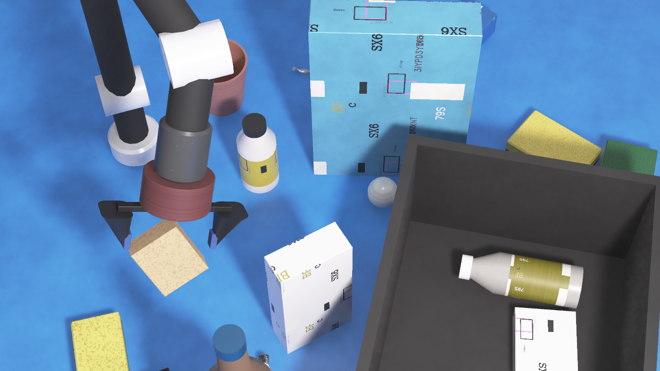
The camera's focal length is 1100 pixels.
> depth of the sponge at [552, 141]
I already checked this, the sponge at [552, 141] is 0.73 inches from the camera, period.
0.73 inches can't be right. It looks like about 57.8 inches.
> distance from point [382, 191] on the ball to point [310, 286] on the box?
About 9.2 inches.
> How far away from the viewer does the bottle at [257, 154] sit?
About 54.6 inches.
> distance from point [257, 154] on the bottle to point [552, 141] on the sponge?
About 15.6 inches.
